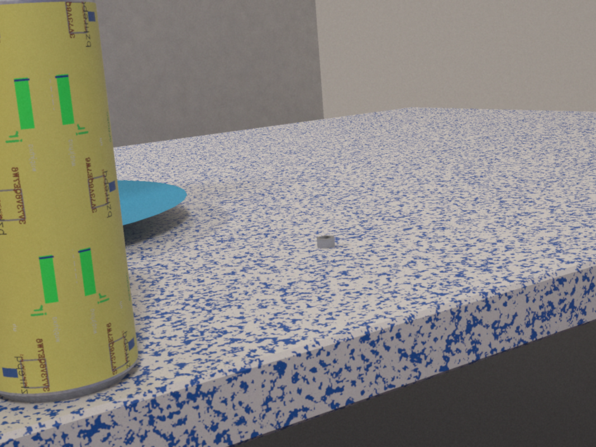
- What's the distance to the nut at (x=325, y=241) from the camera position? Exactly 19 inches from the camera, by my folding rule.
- 19 inches
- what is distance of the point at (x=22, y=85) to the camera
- around 10.7 inches
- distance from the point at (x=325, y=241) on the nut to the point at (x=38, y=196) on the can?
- around 8.9 inches
